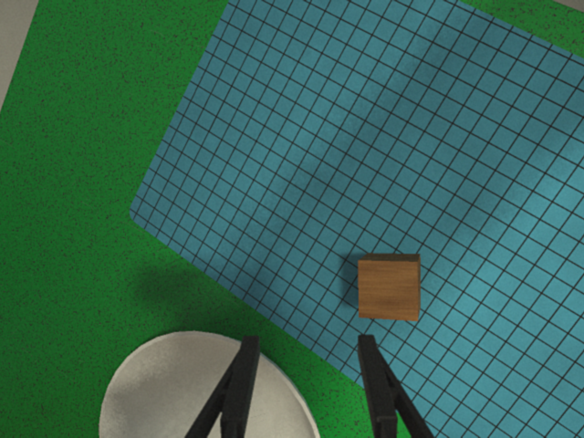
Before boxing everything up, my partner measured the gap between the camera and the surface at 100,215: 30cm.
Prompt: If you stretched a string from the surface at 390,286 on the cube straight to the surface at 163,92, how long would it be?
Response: ~18.8cm

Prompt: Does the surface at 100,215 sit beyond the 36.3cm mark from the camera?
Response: no

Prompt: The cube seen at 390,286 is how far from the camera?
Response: ~20.6cm

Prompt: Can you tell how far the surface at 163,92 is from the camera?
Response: ~27.8cm

